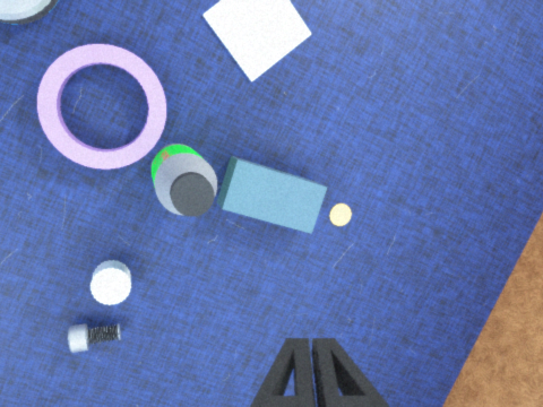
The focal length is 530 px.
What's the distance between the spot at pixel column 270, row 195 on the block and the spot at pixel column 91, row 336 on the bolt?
21.5 cm
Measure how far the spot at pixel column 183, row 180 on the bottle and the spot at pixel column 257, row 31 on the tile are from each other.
20.1 cm
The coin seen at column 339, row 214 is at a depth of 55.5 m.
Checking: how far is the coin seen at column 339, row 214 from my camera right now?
Roughly 55.5 cm. The 55.5 m figure must have the wrong number or unit.
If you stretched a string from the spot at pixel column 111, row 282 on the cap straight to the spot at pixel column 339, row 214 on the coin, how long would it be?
23.7 cm
